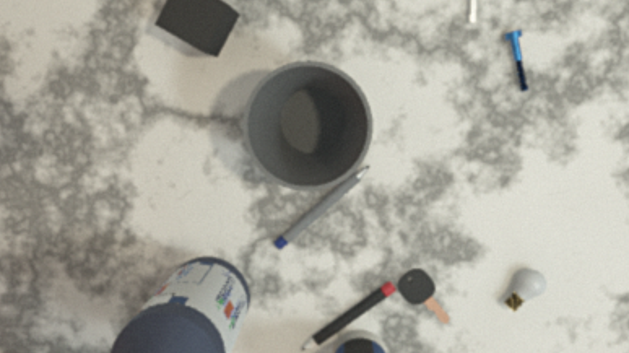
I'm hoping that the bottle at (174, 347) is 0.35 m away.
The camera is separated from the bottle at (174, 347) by 0.3 m.
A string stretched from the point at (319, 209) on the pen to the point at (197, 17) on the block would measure 0.16 m.
